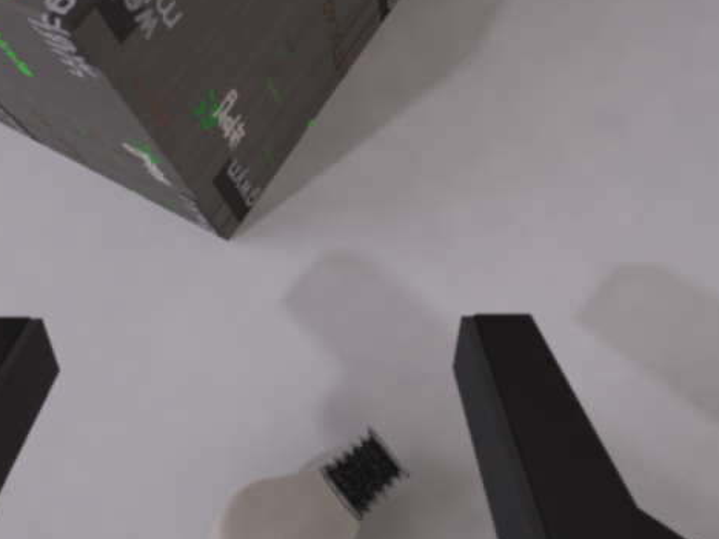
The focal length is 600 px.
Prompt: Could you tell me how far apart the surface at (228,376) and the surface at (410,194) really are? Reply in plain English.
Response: From the surface at (228,376) to the surface at (410,194) it is 6 cm.

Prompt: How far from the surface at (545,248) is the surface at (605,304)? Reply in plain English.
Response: As the crow flies, the surface at (605,304) to the surface at (545,248) is 1.7 cm.

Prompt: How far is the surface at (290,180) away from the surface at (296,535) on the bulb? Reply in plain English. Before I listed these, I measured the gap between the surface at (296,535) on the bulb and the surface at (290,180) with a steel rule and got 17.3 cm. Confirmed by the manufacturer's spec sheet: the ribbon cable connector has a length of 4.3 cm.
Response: Straight-line distance, the surface at (296,535) on the bulb to the surface at (290,180): 17.3 cm.

